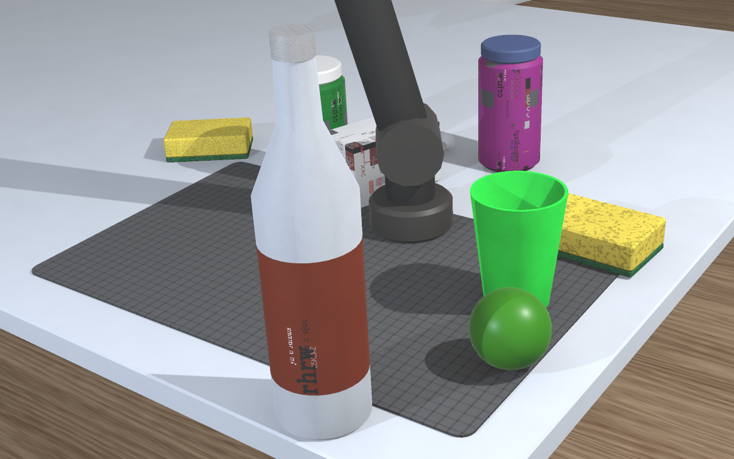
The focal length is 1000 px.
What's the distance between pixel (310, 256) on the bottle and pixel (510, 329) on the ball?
They're about 18.8 centimetres apart.
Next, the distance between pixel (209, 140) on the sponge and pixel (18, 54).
That's roughly 66 centimetres.
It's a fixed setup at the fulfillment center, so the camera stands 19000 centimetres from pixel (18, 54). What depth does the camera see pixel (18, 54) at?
I think there's been a mix-up: it looks like 172 centimetres, not 19000 centimetres.
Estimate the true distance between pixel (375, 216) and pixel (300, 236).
~36 centimetres
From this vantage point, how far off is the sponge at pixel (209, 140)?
It's 123.5 centimetres away.
